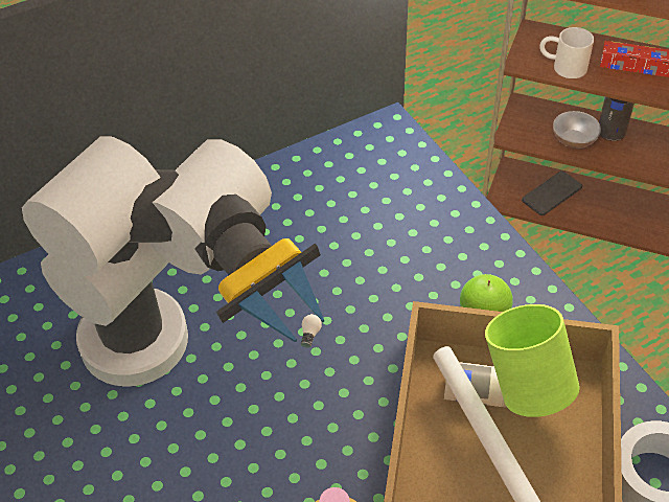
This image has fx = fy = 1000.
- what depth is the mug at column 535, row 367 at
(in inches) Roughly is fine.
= 44
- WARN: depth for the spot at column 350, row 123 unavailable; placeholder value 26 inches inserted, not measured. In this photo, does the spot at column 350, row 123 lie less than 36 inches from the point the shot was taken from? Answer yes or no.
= No
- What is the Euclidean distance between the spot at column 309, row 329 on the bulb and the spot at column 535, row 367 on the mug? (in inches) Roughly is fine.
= 11
